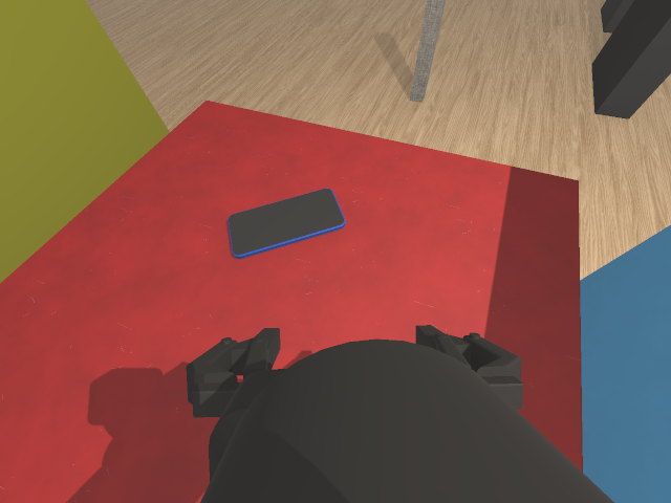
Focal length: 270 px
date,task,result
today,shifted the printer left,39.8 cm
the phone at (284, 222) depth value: 37.5 cm
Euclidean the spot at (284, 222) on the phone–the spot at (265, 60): 225.5 cm
